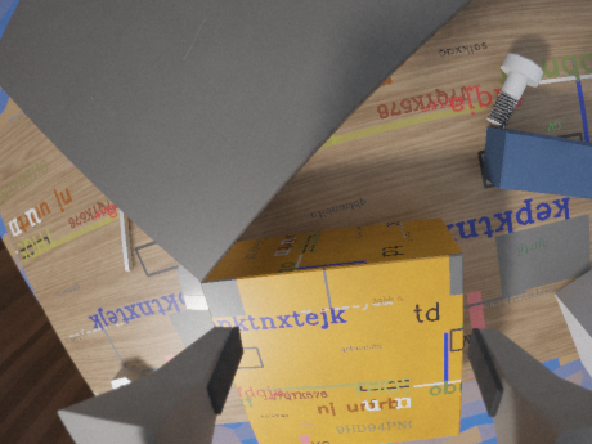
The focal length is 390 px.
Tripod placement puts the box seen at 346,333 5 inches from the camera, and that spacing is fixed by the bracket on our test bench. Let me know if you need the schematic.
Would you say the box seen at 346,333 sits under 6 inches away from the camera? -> Yes.
